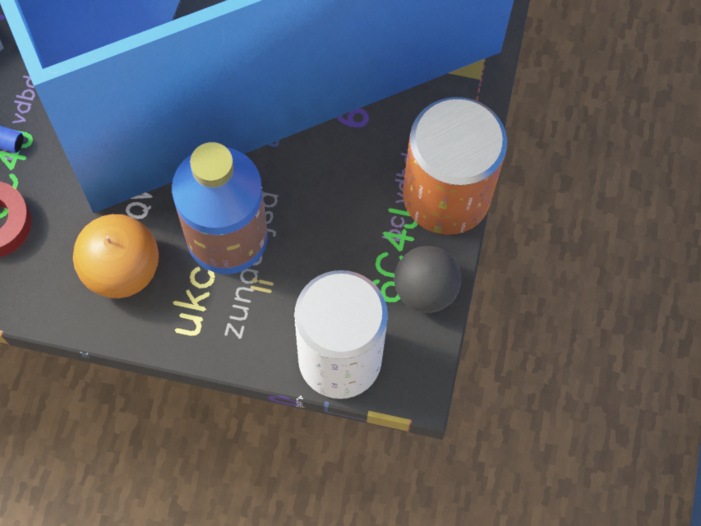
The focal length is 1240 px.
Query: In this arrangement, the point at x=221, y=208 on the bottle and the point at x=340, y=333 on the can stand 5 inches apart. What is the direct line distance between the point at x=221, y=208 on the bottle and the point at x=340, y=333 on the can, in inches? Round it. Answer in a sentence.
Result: Measured in 3D, the distance from the point at x=221, y=208 on the bottle to the point at x=340, y=333 on the can is 5 inches.
